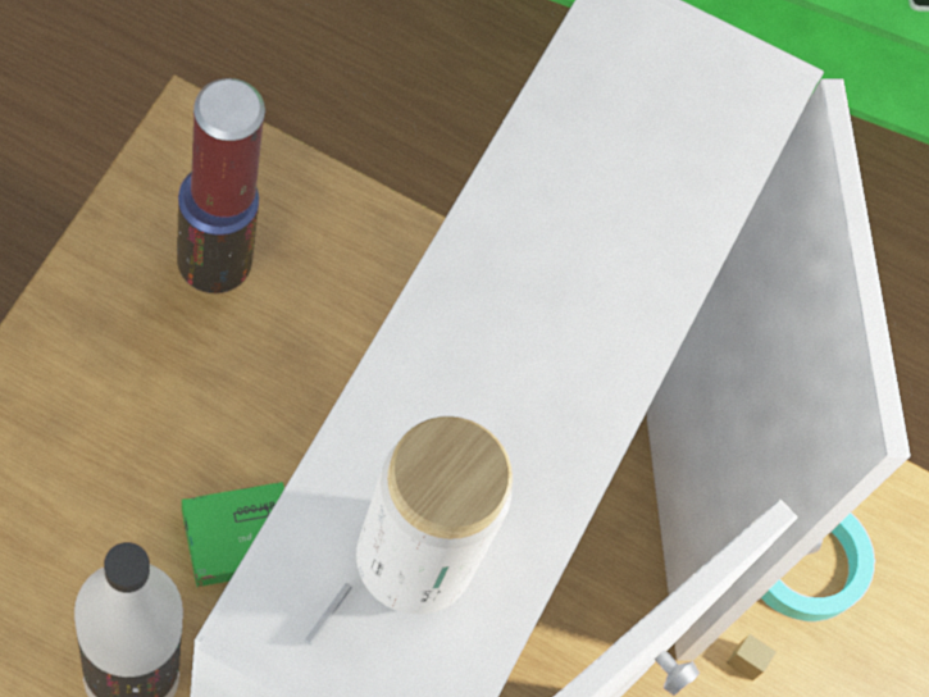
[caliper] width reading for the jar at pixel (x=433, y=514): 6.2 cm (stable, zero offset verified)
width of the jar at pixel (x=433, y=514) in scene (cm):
6.2
